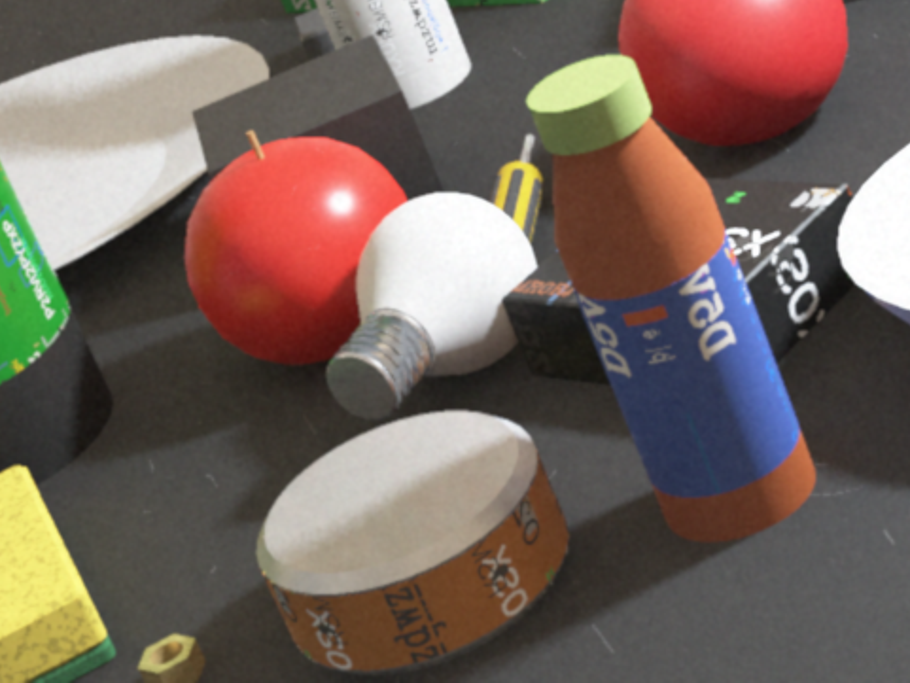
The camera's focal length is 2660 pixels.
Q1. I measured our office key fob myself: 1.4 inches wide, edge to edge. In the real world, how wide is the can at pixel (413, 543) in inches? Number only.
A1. 3.3

